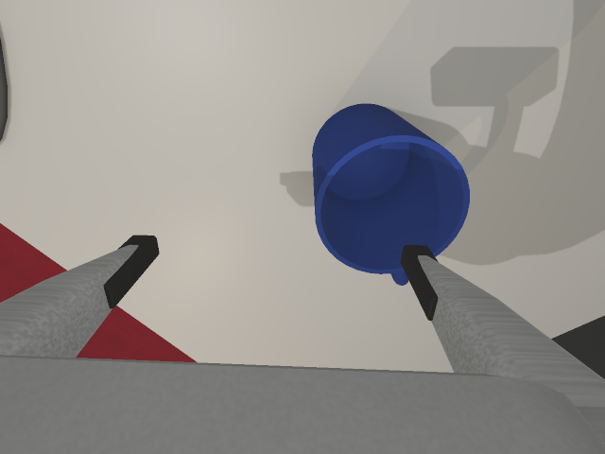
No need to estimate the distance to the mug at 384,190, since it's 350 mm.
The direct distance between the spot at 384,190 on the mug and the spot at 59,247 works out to 396 mm.
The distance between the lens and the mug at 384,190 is 350 mm.
